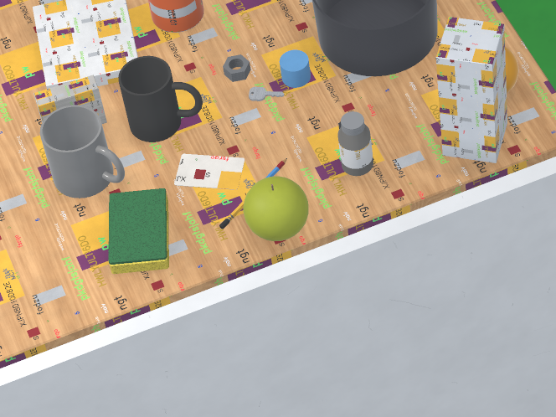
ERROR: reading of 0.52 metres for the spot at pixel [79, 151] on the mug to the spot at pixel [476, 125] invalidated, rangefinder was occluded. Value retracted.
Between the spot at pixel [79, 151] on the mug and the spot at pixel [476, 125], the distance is 0.51 metres.
